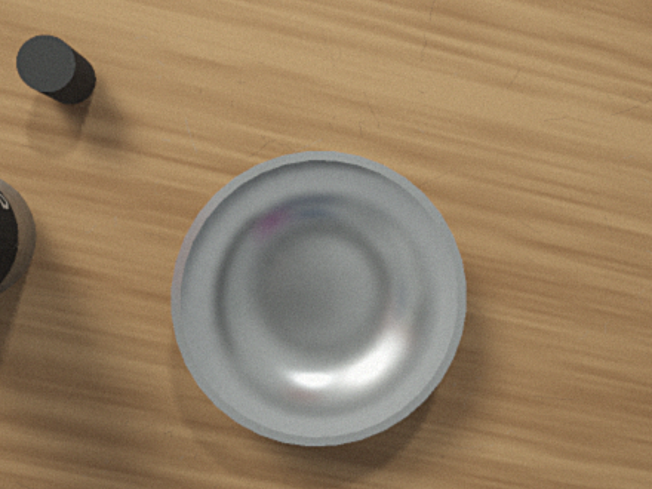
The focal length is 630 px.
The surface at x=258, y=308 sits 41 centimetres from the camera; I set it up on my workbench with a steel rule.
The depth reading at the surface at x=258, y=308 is 41 centimetres.
